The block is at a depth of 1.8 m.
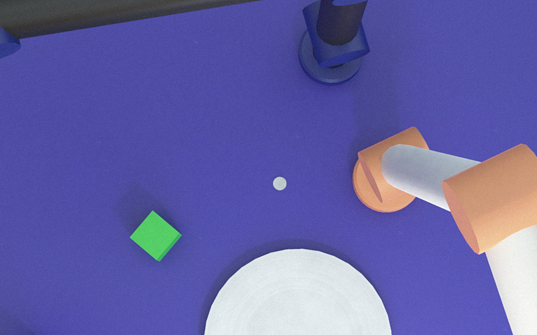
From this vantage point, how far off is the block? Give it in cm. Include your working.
Depth = 180.0 cm, as given
There's nothing to calculate: the depth is 180.0 cm.
